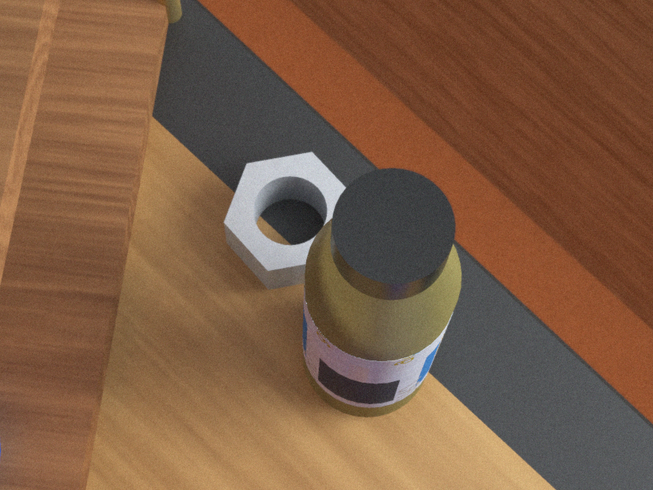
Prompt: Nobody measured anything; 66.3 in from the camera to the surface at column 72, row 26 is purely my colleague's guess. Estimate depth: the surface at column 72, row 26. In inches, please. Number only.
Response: 17.6

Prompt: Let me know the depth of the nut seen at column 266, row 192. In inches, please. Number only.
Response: 16.8

